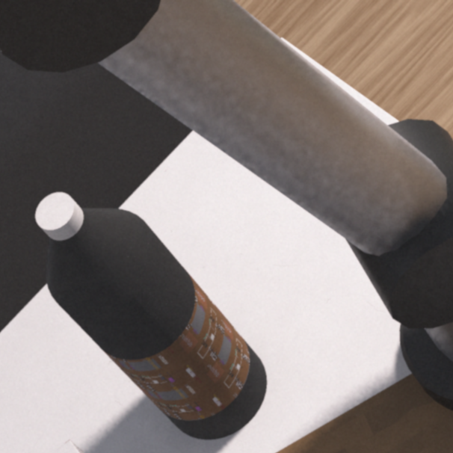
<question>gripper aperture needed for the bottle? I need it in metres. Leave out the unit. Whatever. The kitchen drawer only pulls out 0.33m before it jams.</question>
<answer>0.09</answer>
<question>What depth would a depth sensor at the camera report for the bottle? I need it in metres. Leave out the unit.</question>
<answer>1.65</answer>
